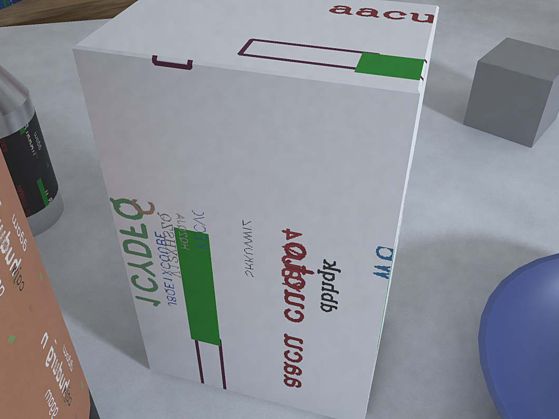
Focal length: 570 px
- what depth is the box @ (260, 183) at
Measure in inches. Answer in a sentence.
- I'd say 6.9 inches.
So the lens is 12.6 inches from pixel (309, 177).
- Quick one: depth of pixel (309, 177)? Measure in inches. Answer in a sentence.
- That's given as 12.6 inches.
